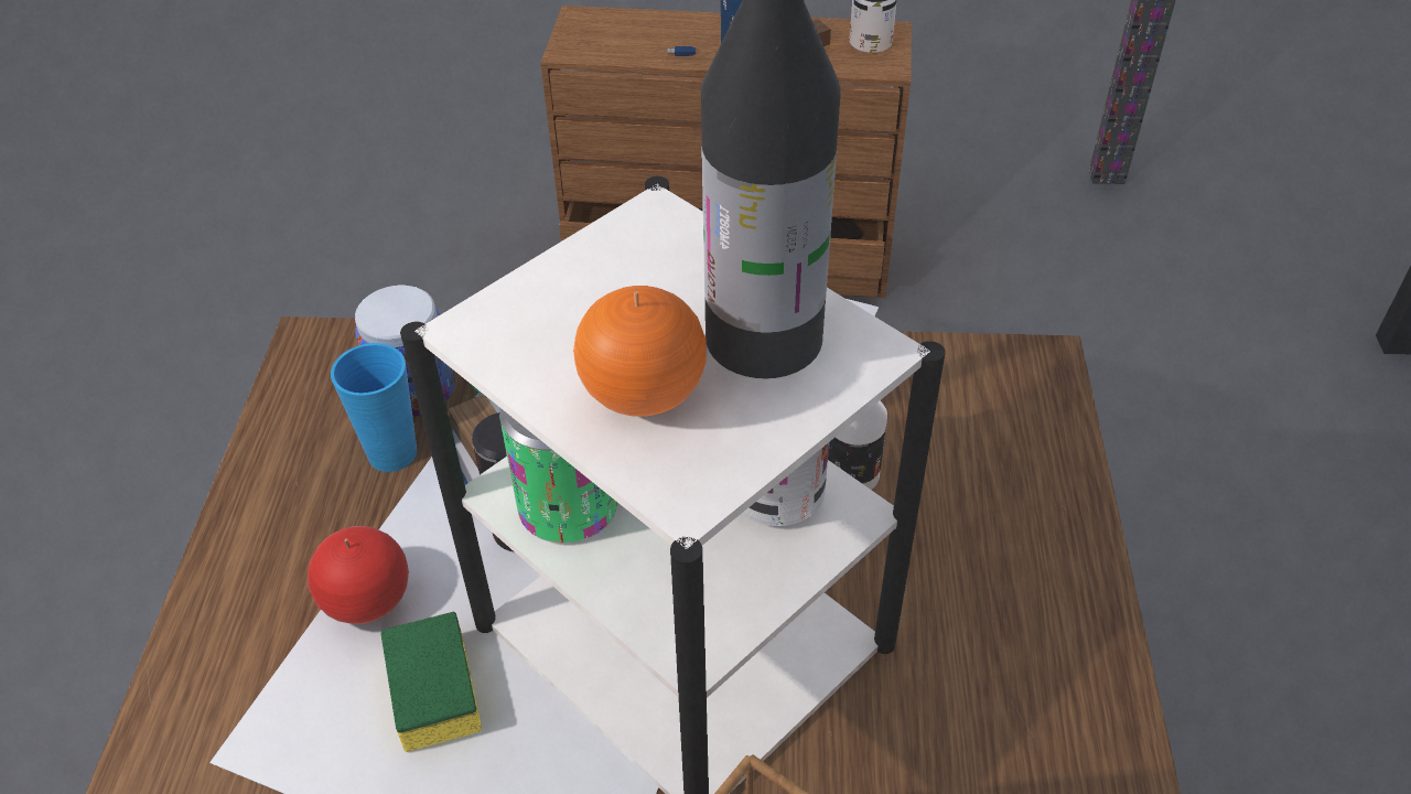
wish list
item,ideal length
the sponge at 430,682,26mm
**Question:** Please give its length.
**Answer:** around 100mm

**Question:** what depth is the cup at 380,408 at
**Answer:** around 1133mm

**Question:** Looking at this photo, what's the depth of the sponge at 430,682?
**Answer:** around 1004mm

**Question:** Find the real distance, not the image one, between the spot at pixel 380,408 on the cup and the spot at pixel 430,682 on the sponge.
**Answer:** around 260mm

